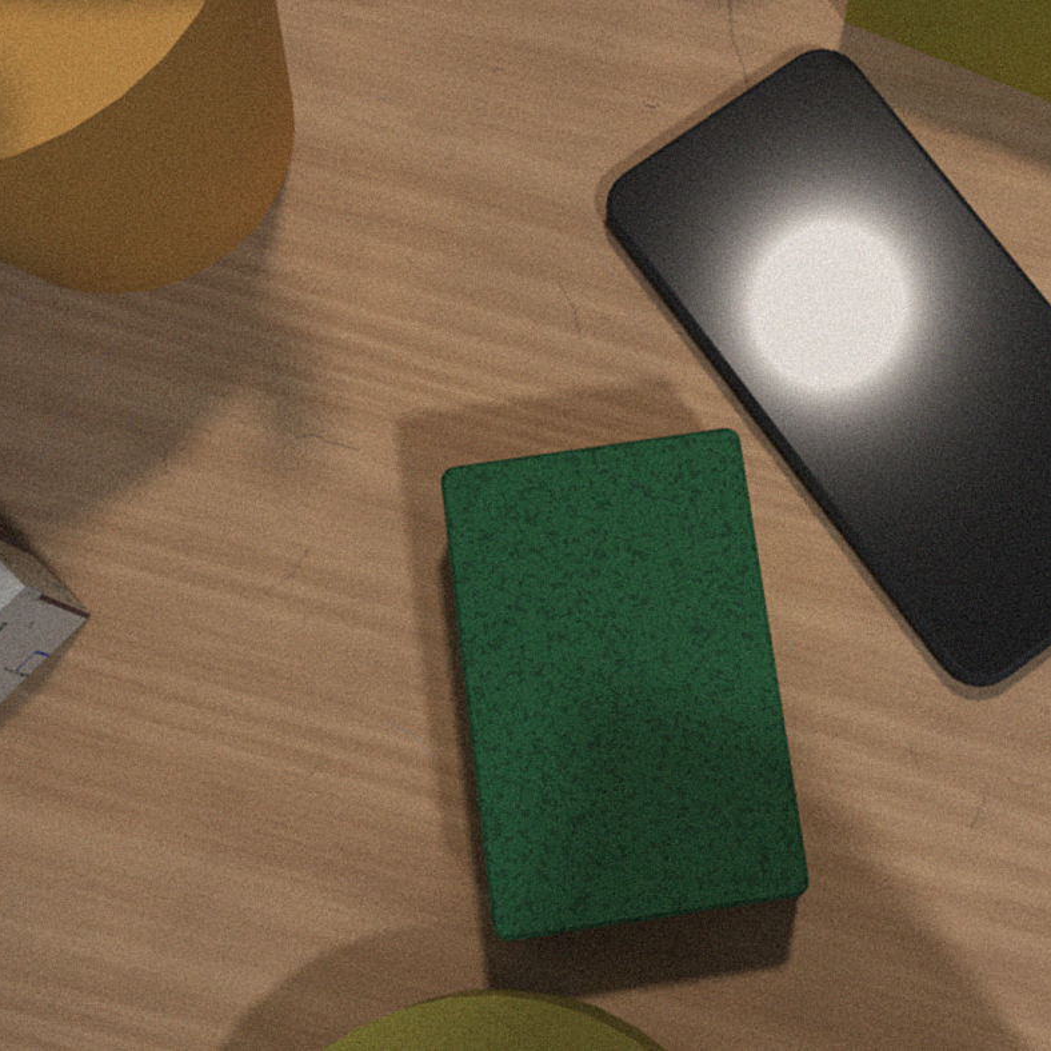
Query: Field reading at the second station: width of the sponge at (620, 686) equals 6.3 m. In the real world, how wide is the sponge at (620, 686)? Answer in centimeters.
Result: I think there's been a mix-up: it looks like 6.3 cm, not 6.3 m.
